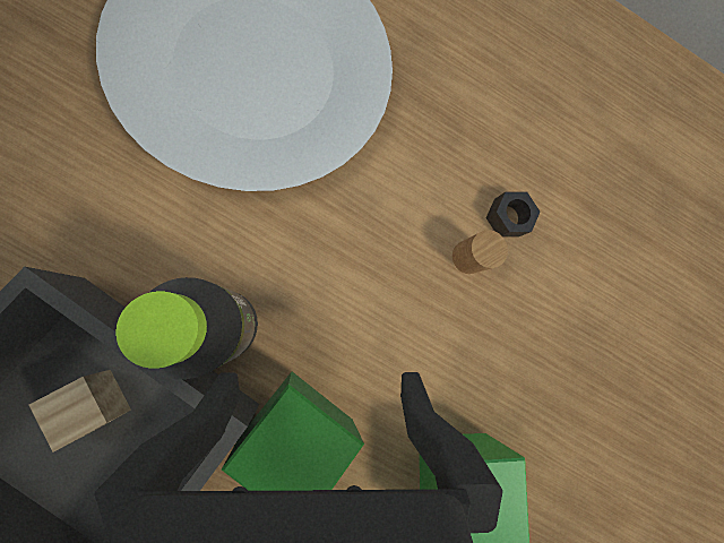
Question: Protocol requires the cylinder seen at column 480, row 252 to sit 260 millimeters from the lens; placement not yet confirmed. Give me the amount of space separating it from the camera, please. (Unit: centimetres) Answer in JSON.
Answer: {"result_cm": 25.1}

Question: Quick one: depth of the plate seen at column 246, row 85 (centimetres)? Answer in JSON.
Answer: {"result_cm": 27.1}

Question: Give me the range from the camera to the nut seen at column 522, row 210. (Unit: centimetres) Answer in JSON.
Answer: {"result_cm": 29}

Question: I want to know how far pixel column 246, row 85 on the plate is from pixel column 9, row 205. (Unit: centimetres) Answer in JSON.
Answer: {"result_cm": 17.8}

